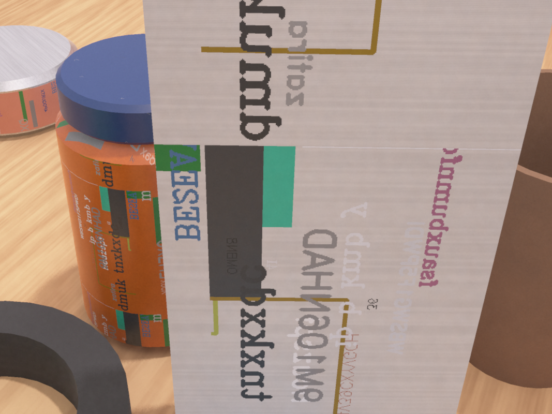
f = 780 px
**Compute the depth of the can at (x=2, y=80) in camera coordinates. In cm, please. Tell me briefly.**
Maybe 42.5 centimeters.

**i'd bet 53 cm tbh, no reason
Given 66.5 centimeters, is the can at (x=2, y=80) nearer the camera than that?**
yep

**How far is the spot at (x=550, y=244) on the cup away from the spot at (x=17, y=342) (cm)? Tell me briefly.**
Estimated: 19.2 centimeters.

